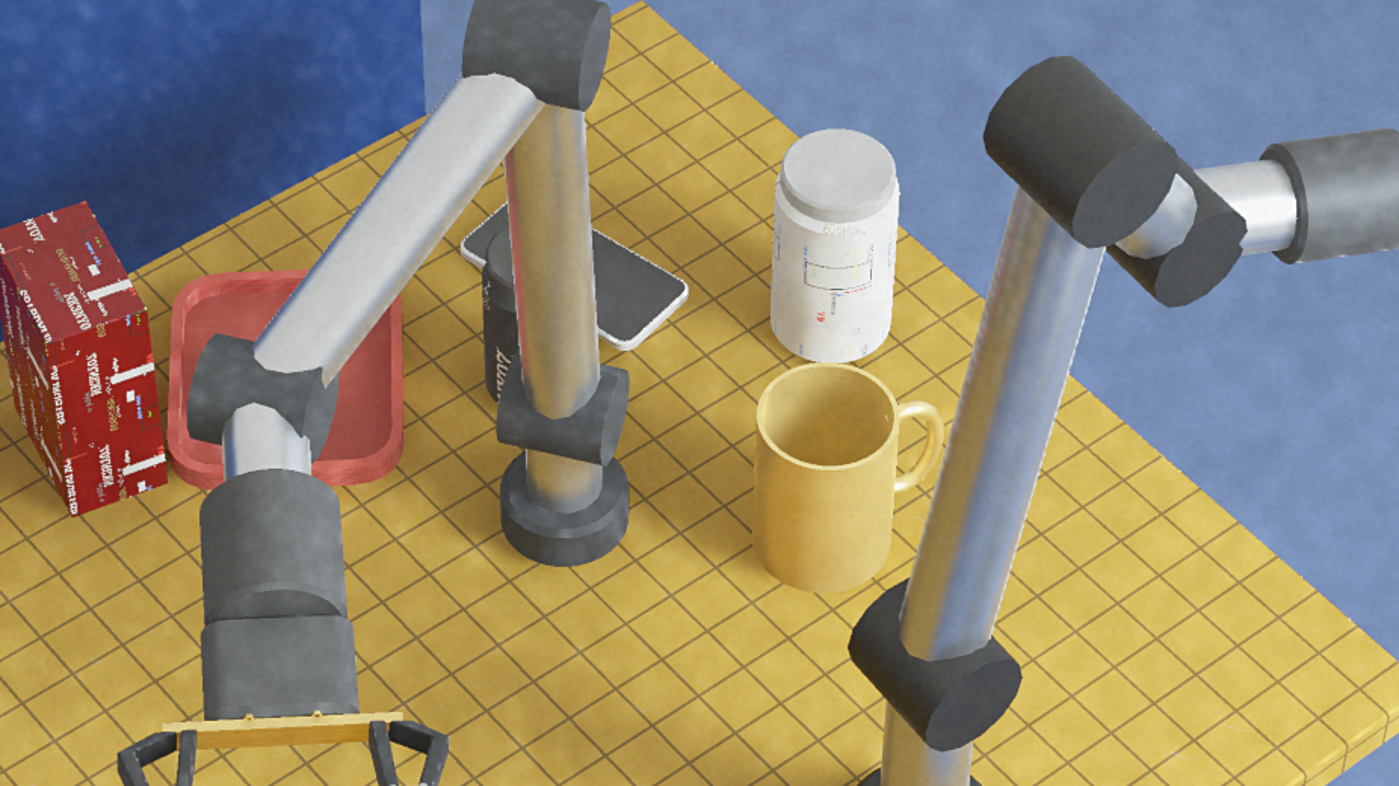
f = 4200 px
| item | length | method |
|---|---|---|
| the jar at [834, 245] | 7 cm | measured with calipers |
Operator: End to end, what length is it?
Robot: 7 cm.
